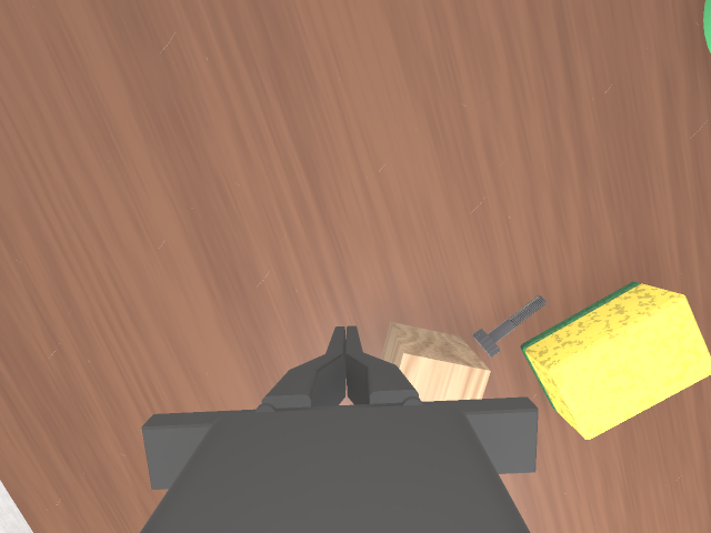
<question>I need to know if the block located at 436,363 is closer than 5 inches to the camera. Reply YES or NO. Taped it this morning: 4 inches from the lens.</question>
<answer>YES.</answer>
